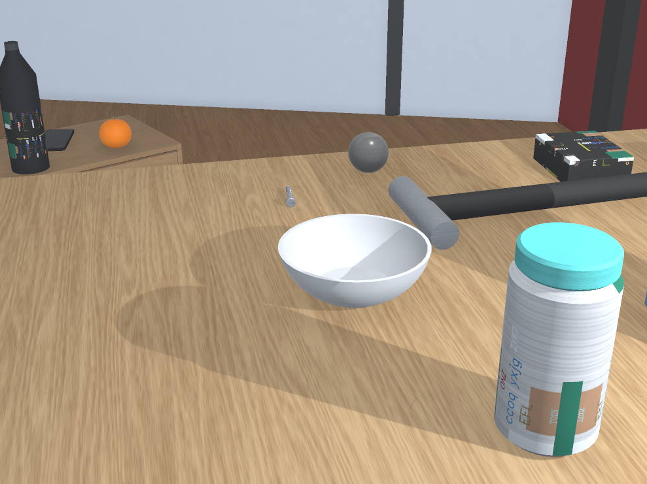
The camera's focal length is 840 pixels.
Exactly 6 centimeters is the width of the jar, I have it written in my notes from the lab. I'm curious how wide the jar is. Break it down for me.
Physical size = 6.0 cm (as stated)
So the width is 6.0 cm.
